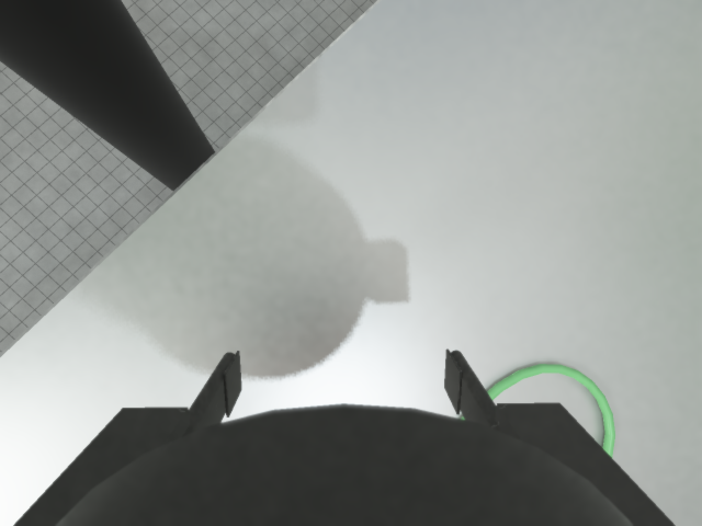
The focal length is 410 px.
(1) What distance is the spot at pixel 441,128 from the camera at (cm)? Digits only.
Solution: 20.9
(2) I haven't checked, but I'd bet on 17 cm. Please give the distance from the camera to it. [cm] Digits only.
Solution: 20.9
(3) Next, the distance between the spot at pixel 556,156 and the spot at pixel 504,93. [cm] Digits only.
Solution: 4.3
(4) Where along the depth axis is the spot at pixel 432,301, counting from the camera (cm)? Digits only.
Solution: 20.3
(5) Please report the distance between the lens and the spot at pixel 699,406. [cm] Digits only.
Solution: 21.9
